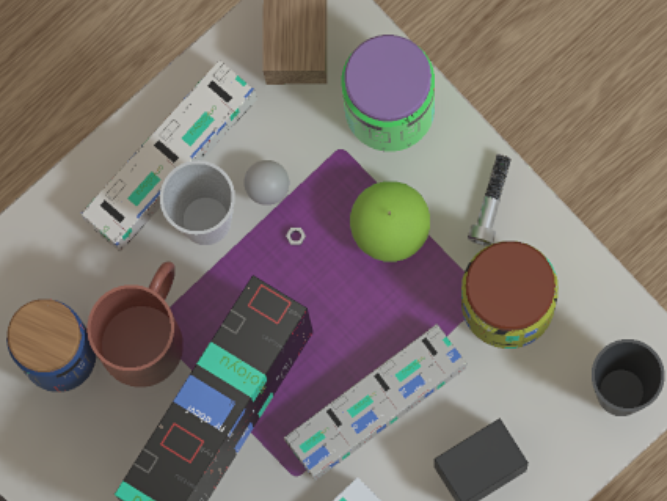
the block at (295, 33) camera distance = 307 cm
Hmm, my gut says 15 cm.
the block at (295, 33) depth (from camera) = 307 cm
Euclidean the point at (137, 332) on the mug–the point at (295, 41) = 31 cm
